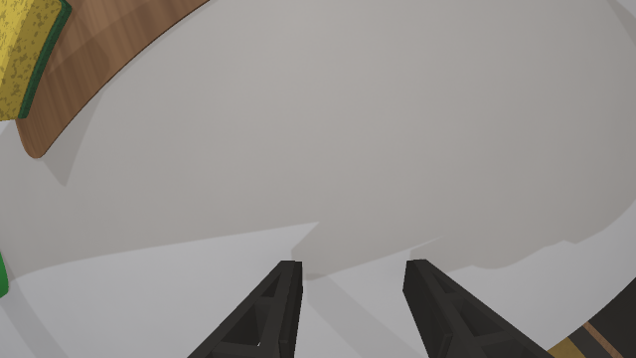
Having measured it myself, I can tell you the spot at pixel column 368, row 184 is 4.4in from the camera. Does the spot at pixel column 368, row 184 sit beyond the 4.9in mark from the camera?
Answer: no
